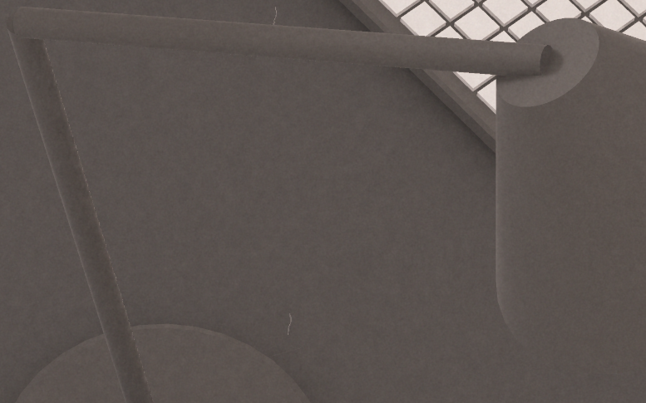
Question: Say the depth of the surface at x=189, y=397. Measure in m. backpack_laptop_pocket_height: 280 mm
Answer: 1.51 m

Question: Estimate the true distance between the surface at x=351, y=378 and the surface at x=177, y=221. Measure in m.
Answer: 0.12 m

